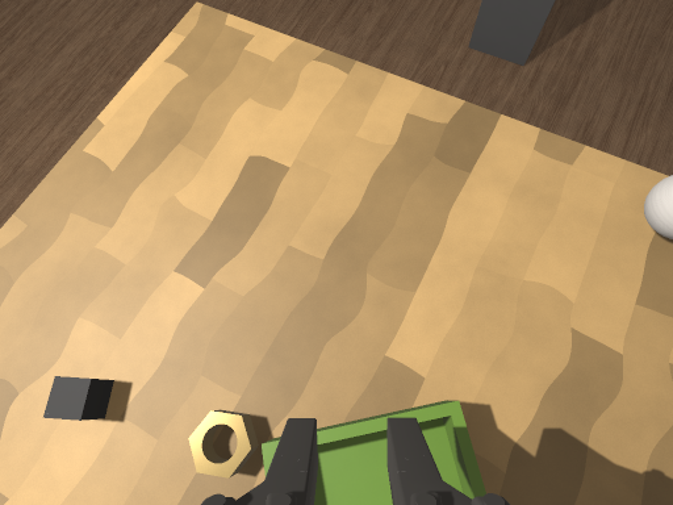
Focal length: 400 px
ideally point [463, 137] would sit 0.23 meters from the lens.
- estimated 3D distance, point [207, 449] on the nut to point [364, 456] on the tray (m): 0.091
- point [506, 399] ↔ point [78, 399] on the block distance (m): 0.252
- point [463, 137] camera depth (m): 0.3
